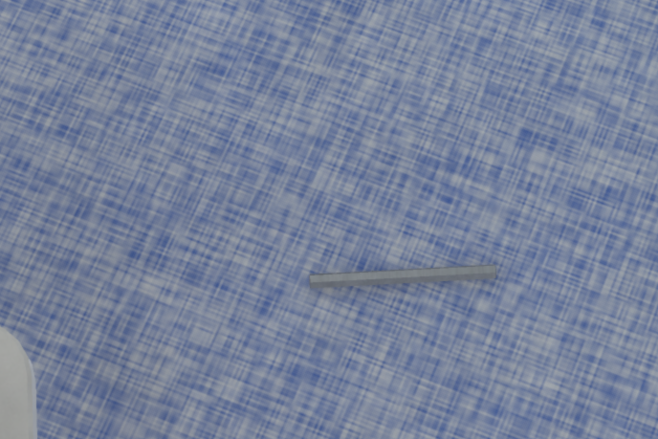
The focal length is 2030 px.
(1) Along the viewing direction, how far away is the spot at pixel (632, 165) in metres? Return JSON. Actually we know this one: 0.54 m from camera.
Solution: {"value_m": 0.54}
